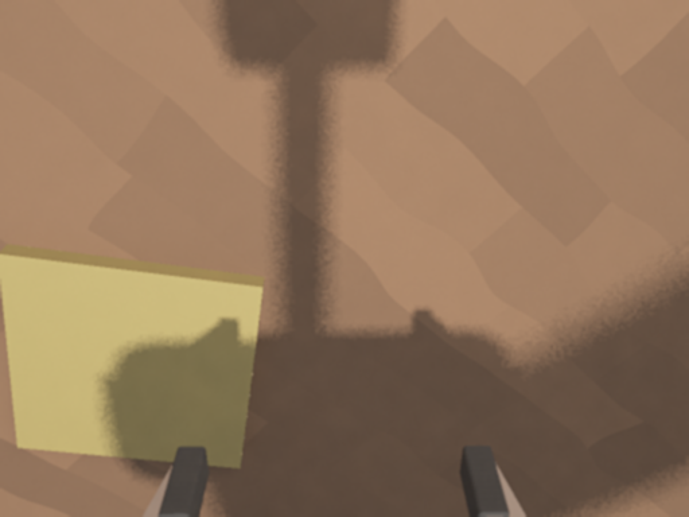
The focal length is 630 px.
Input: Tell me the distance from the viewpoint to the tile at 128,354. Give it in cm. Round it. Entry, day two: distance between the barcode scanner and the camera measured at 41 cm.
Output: 22 cm
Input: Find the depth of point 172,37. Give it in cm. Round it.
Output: 18 cm
